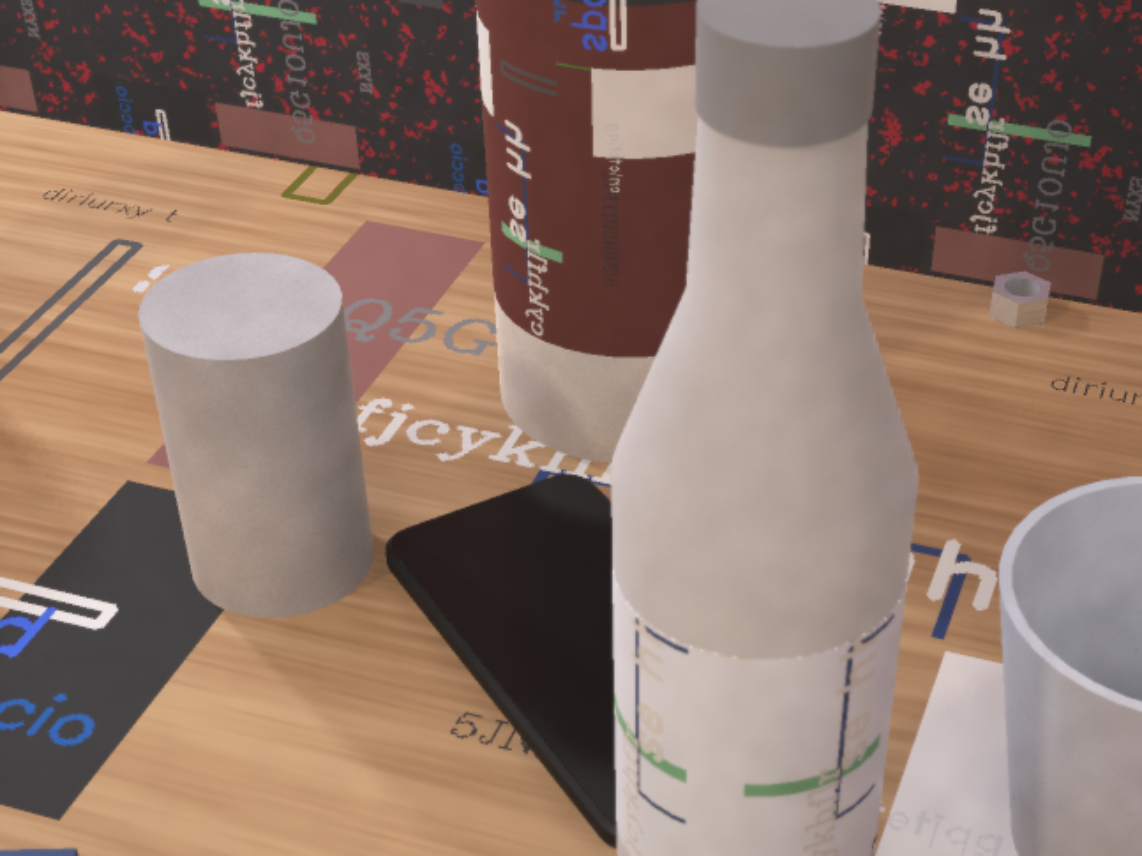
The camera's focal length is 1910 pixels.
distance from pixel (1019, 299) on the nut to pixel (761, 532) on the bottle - 34.5 centimeters
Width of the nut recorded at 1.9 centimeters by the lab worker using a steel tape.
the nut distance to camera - 66.9 centimeters
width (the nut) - 1.9 centimeters
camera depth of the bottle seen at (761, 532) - 35.3 centimeters
